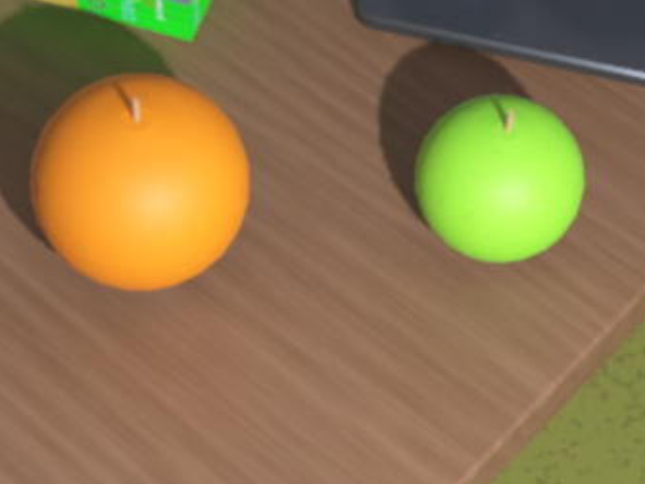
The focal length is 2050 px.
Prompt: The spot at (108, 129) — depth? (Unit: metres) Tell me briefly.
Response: The camera sees the spot at (108, 129) at a depth of 0.71 m.

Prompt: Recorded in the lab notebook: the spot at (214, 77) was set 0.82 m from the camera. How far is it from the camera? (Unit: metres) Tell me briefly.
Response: In camera coordinates, the spot at (214, 77) has a depth of 0.82 m.

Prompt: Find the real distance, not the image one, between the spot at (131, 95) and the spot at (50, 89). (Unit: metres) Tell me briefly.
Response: Between the spot at (131, 95) and the spot at (50, 89), the distance is 0.1 m.

